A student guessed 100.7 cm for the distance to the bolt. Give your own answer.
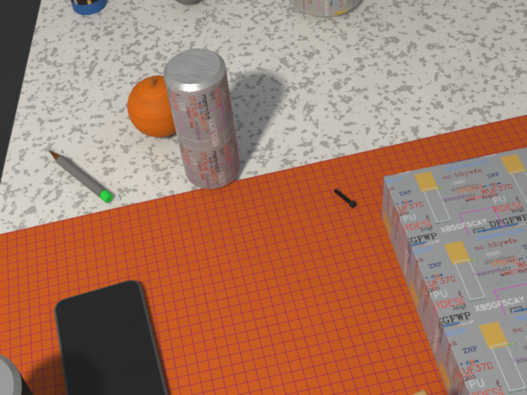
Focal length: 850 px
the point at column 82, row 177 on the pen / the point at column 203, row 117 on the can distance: 16 cm
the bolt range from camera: 76.2 cm
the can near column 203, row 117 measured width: 5.1 cm
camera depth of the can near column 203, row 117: 72 cm
